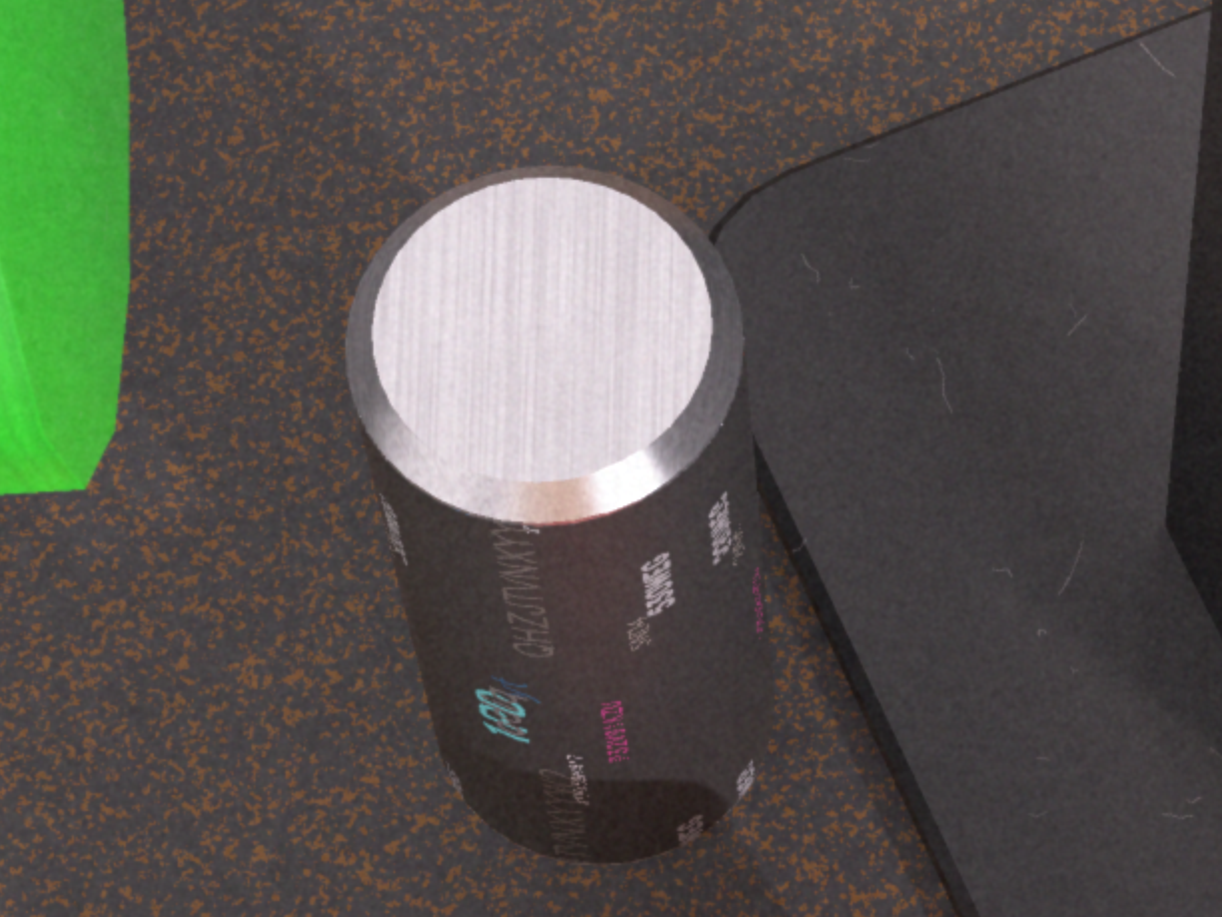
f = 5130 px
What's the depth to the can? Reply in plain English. The can has a depth from the camera of 67.1 cm.
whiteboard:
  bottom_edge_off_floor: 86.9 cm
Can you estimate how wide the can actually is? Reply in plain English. In reality, the can is 5.2 cm wide.
